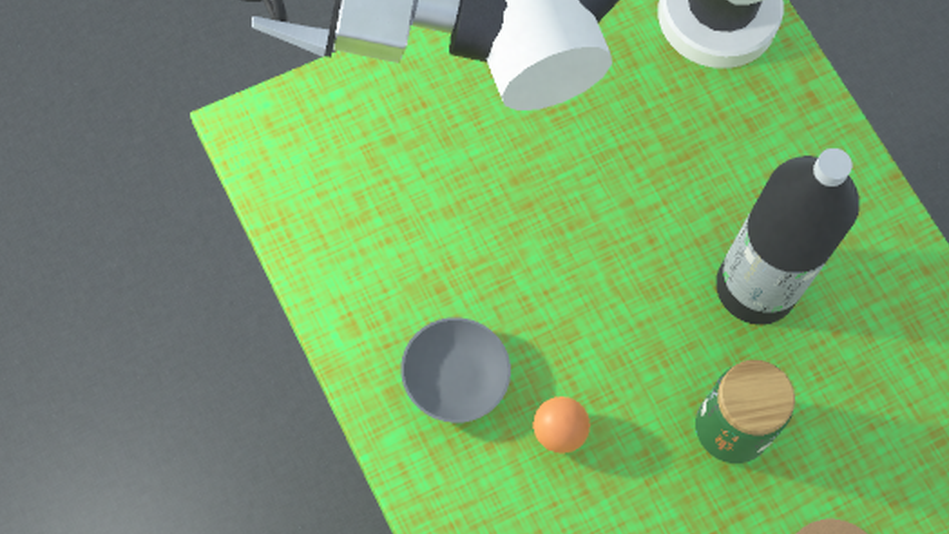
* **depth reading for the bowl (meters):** 1.61
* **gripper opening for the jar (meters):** 0.07
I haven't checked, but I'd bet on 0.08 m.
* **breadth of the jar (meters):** 0.07
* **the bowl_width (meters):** 0.11
